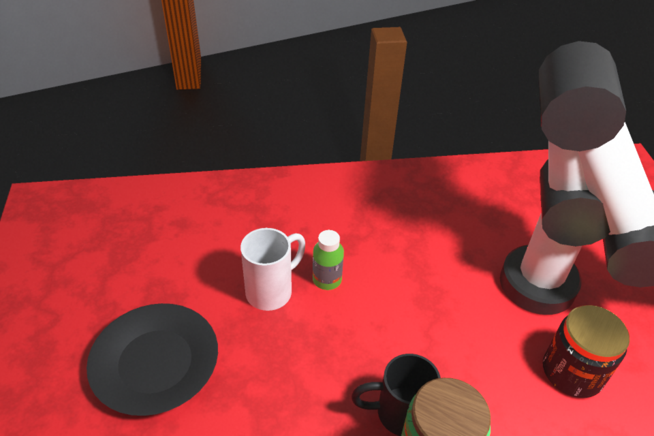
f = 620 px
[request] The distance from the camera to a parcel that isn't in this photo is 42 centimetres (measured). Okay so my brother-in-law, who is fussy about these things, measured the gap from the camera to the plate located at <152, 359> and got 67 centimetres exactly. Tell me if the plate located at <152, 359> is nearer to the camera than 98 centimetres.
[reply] Yes
